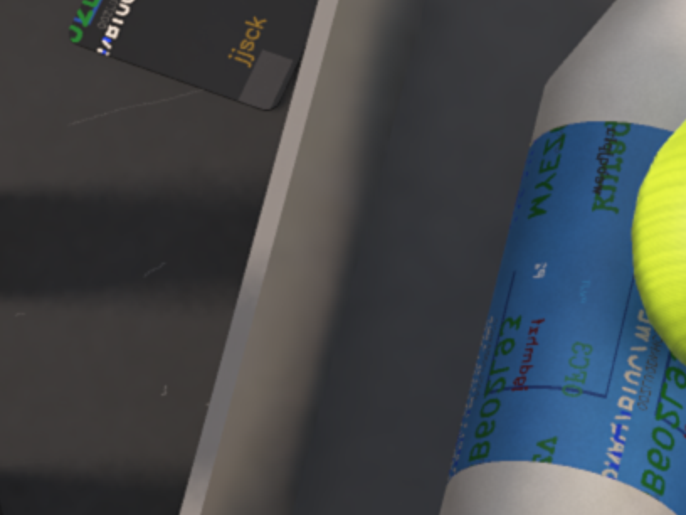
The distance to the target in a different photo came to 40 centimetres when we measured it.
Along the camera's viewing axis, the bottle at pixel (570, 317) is 110 centimetres out.
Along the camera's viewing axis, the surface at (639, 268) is 107 centimetres out.
